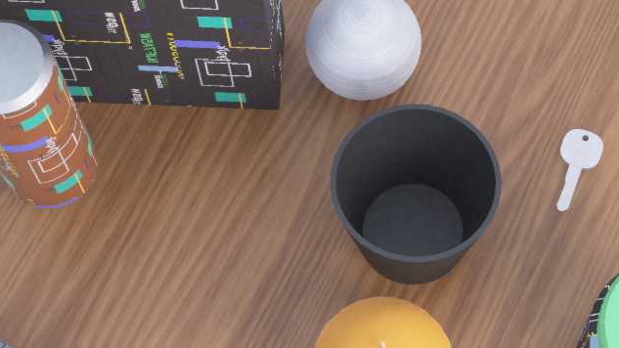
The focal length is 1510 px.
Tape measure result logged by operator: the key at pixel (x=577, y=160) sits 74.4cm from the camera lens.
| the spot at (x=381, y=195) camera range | 74.1cm. |
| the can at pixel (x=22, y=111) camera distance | 65cm. |
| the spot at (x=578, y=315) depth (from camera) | 71.6cm. |
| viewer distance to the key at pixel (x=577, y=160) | 74.4cm. |
